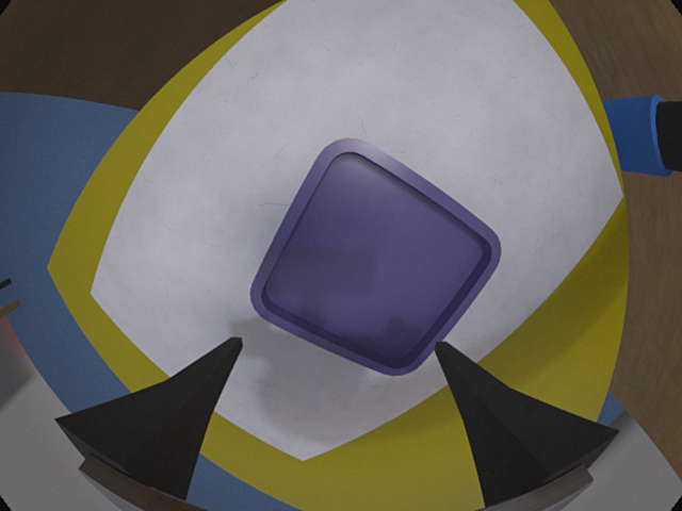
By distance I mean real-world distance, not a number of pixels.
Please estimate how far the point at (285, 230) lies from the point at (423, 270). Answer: 3.2 in
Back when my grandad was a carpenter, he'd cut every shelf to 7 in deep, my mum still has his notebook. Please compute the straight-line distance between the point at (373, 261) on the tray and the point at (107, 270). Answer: 8.4 in
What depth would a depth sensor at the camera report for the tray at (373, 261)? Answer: 5.8 in
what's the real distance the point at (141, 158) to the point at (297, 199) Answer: 4.8 in
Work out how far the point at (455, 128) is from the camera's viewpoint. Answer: 4.9 in
